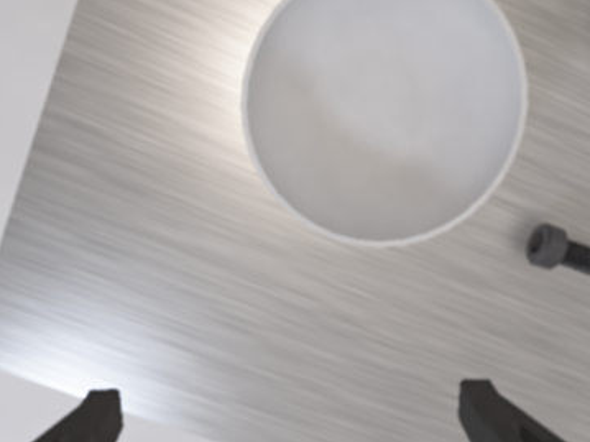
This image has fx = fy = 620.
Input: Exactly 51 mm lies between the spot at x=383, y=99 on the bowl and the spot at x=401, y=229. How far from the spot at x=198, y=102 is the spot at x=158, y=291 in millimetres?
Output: about 79 mm
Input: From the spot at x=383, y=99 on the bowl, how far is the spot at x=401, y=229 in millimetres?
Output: 51 mm
